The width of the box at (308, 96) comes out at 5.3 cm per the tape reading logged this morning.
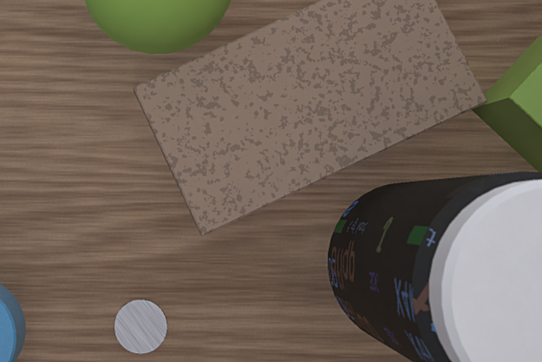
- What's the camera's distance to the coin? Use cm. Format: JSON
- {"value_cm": 30.4}
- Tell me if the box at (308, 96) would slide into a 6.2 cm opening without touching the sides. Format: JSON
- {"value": true}
